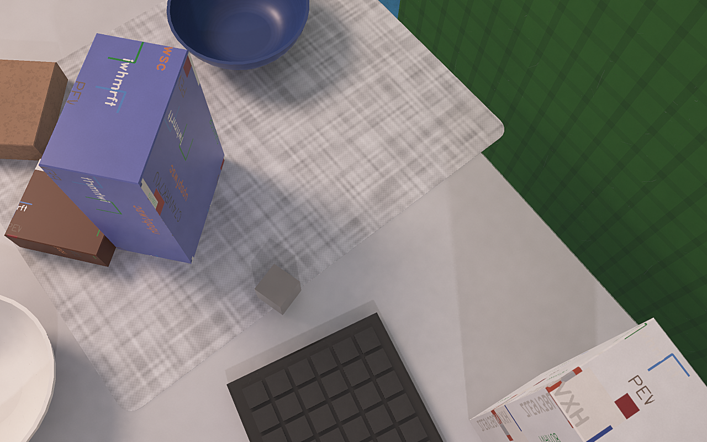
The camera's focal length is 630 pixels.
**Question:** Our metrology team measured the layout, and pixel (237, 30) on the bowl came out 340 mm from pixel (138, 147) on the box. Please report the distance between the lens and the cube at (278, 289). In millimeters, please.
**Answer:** 639

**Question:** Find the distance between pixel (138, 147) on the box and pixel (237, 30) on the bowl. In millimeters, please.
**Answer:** 340

